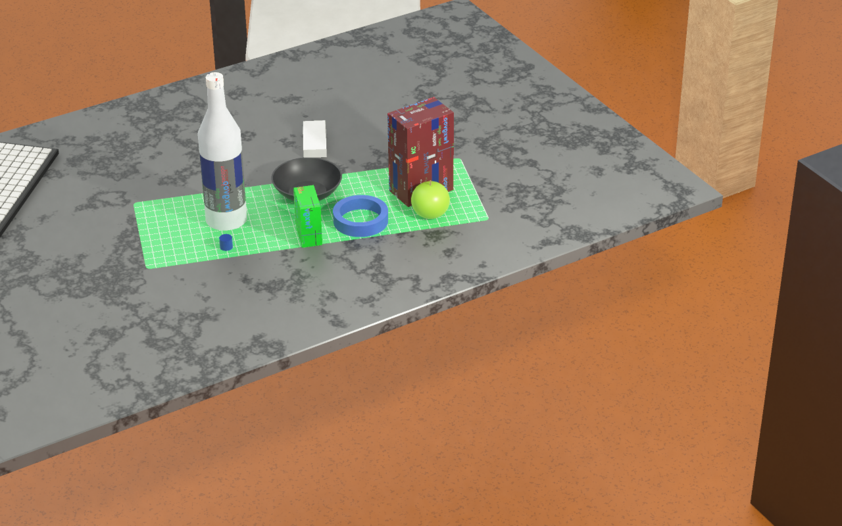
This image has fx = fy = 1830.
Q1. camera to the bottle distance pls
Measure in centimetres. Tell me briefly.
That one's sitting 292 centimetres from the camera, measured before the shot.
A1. 292 centimetres, as you mentioned.

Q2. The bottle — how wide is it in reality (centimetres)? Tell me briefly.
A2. 7 centimetres

